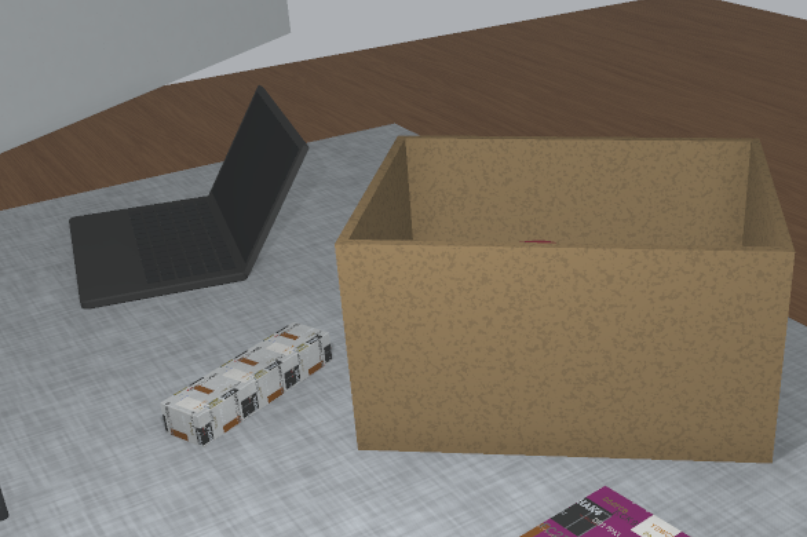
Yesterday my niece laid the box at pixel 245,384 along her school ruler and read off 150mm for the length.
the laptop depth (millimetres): 1142
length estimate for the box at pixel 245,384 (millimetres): 150
